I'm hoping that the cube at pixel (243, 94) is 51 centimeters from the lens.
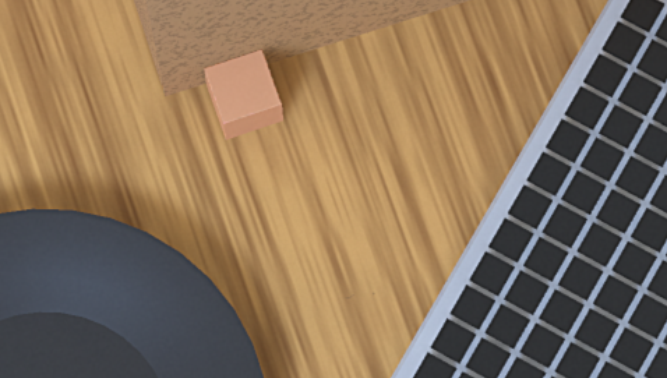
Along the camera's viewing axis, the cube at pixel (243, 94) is 175 centimeters out.
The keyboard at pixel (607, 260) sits 174 centimeters from the camera.
